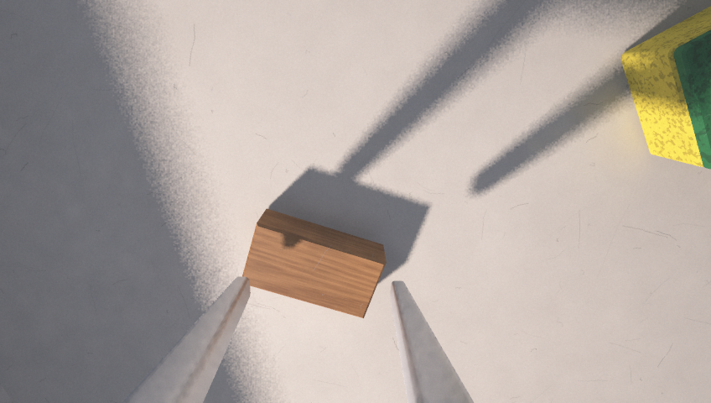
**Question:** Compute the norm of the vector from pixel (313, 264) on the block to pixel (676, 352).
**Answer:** 0.248 metres

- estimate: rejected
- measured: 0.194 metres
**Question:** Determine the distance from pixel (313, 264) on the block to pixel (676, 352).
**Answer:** 0.194 metres

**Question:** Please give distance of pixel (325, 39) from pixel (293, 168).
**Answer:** 0.053 metres

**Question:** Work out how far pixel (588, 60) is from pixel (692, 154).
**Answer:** 0.051 metres

